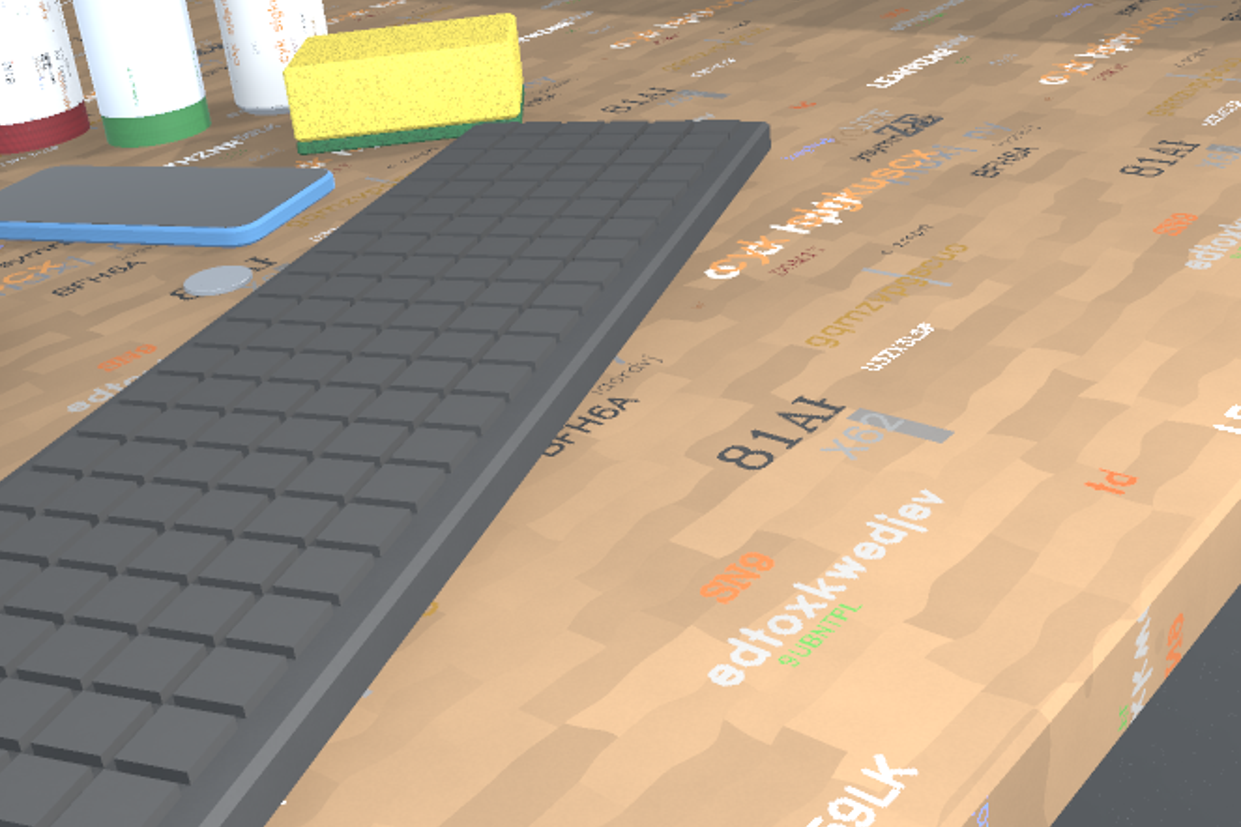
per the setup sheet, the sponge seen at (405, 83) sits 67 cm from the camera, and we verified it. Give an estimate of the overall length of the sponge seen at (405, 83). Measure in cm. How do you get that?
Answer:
Distance from the camera: about 67.0 cm (your figure)
Opposite edges: (289, 98), (522, 70)
Size in the image = sqrt((522 - 289)^2 + (98 - 70)^2) = 235 px
Focal length: about 1490 px
Actual size = distance from the camera * size in the image / focal length = 67.0 * 235 / 1490 = 10.6 cm
